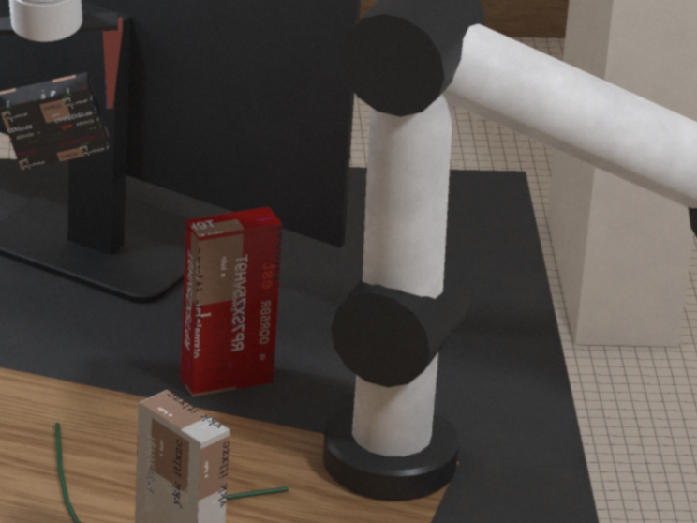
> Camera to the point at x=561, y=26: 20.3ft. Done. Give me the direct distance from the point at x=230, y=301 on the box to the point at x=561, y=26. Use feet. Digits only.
8.8
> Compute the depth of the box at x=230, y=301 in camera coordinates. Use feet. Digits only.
11.9
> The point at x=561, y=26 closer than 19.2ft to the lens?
no
